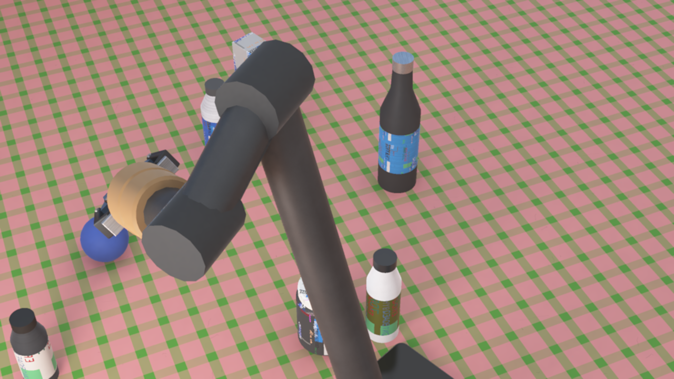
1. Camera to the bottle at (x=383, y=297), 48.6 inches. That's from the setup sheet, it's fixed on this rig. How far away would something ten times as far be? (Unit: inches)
486 inches
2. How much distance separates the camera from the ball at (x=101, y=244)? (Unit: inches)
~53.5 inches
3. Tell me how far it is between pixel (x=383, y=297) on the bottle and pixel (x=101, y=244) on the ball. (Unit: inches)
~16 inches
